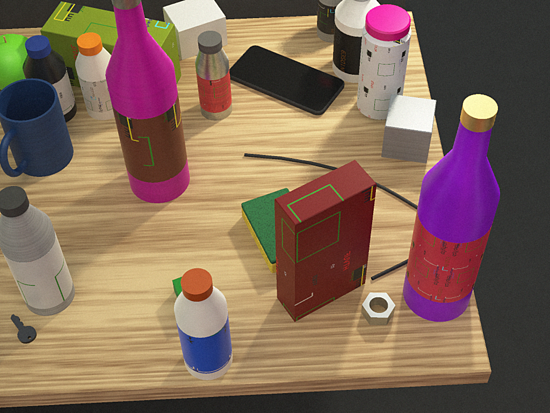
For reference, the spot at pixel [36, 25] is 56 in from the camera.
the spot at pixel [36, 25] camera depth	56 in.
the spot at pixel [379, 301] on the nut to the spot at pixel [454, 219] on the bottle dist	7 in.
